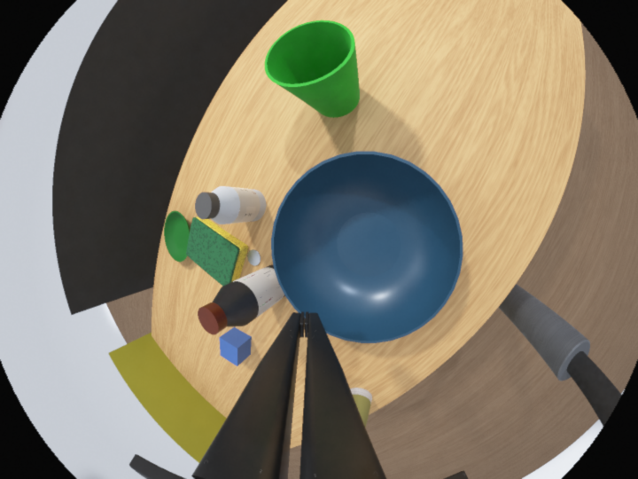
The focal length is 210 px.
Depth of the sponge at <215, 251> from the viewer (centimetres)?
29.7 cm

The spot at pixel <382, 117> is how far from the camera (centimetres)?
21.9 cm

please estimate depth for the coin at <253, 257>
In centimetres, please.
30.3 cm

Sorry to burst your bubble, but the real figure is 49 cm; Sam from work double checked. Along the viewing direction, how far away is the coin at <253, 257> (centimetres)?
49 cm

